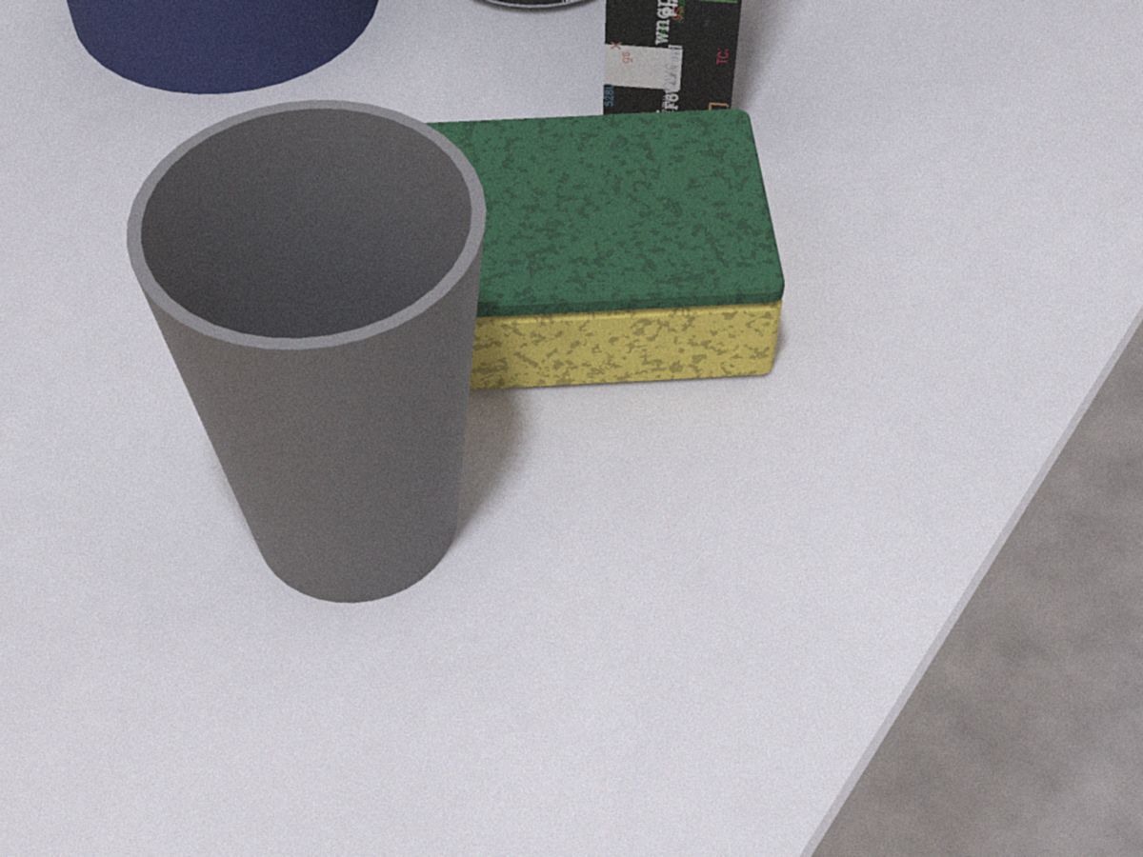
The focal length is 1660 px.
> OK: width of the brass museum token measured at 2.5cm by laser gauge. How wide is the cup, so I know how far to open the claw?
~7cm
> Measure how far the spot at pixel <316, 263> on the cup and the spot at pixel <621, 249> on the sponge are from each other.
~8.9cm
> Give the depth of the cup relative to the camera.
~40.7cm
